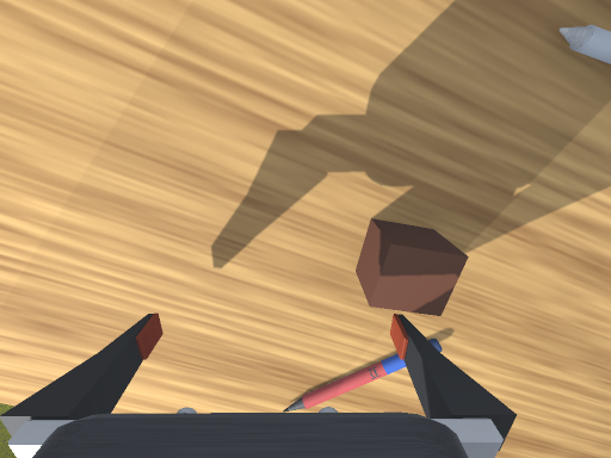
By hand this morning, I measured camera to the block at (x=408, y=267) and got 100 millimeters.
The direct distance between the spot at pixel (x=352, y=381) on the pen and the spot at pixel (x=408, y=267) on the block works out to 89 millimeters.
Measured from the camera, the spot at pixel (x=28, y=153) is 106 millimeters away.
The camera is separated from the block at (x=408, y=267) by 100 millimeters.
